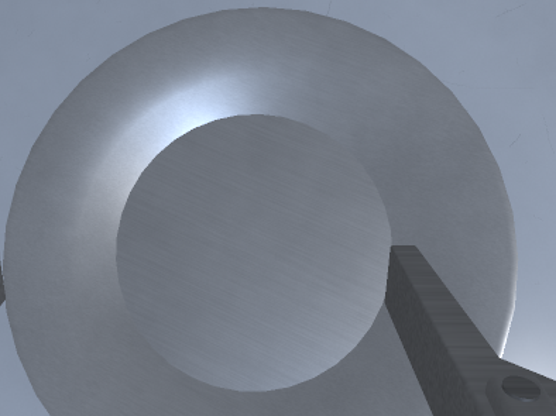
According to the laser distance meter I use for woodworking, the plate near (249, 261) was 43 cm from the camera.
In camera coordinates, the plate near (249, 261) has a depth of 43 cm.
